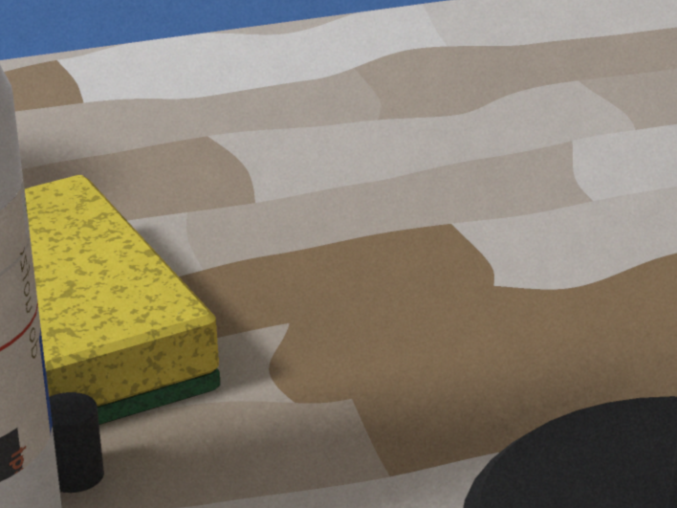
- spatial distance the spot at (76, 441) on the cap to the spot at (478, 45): 32 cm.
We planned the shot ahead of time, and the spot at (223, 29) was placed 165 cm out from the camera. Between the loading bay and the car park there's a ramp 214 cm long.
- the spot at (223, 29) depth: 165 cm.
